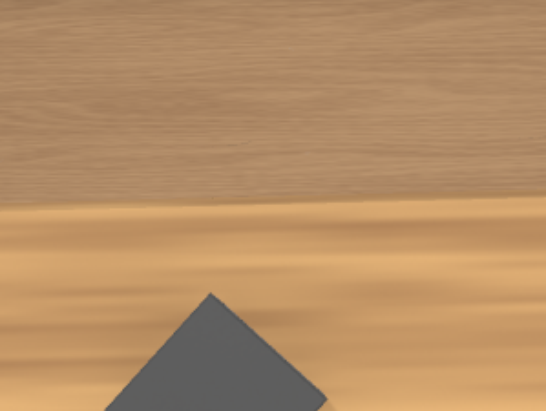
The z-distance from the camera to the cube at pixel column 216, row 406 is 16.9 cm.
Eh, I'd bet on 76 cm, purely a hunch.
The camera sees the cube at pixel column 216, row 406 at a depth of 16.9 cm.
